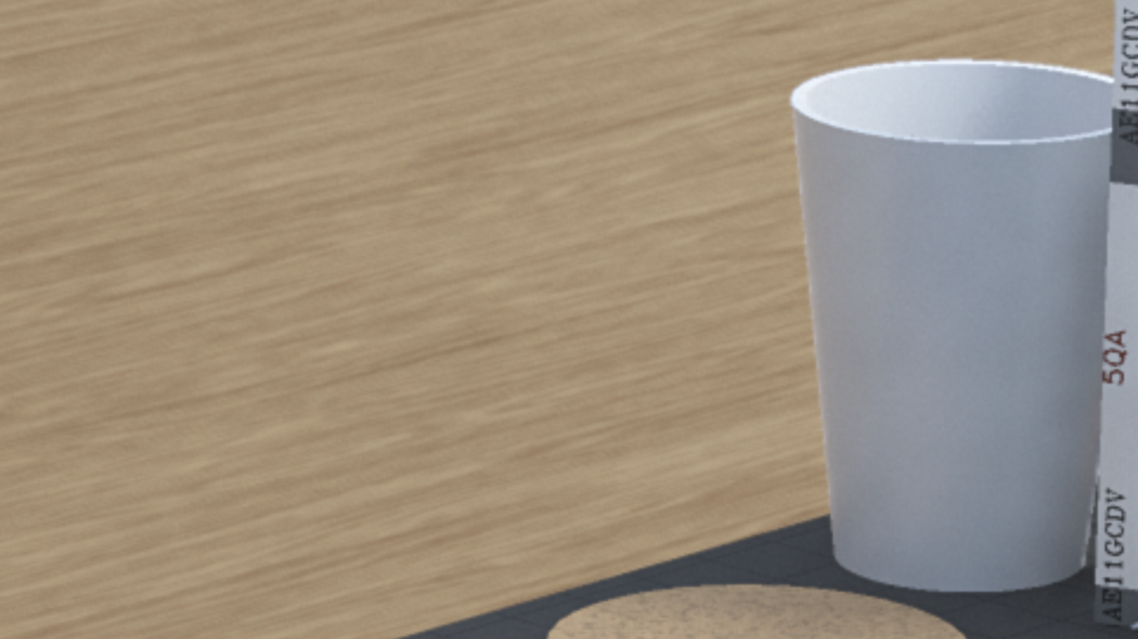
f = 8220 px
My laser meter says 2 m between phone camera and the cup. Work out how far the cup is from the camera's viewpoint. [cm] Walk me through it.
Depth = 200.0 cm (given)
So the depth is 200.0 cm.
